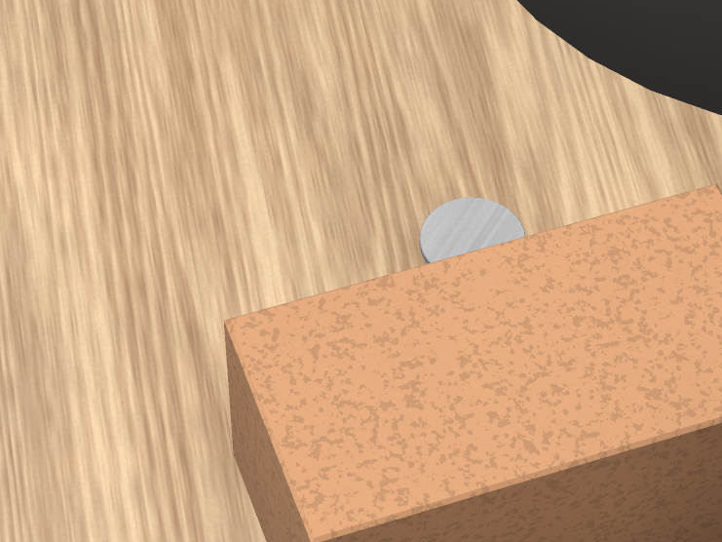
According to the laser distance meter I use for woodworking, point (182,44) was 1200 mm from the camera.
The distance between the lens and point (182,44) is 1200 mm.
